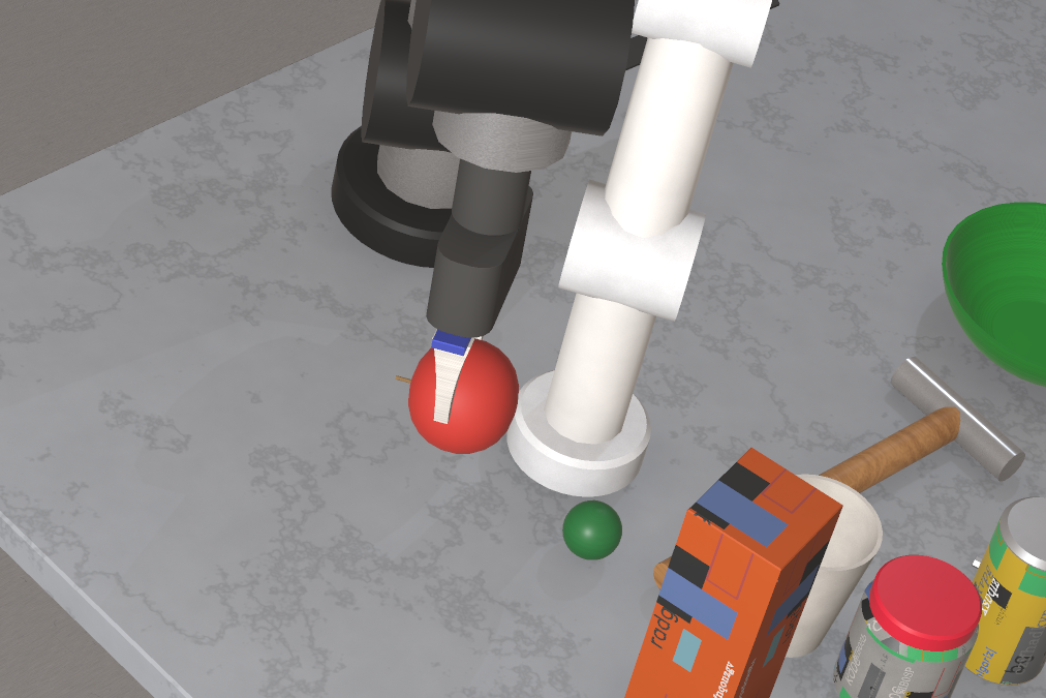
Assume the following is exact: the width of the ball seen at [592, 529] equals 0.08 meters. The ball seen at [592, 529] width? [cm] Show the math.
Physical size = 8.0 cm (as stated)
Answer: 8.0 cm
